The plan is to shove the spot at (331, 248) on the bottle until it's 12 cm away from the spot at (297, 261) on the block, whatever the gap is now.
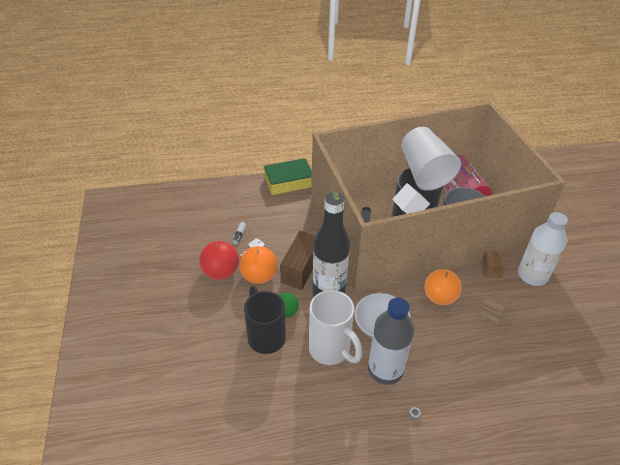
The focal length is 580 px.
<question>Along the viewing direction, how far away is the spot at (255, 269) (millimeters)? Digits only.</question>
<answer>1021</answer>
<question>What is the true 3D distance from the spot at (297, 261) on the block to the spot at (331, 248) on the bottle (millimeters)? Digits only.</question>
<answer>123</answer>
